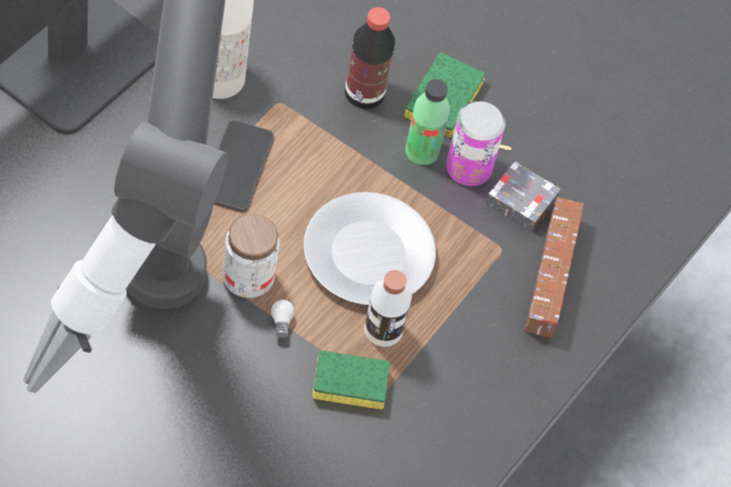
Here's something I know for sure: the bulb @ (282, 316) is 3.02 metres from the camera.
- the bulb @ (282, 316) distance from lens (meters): 3.02
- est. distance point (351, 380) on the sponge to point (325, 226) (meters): 0.25
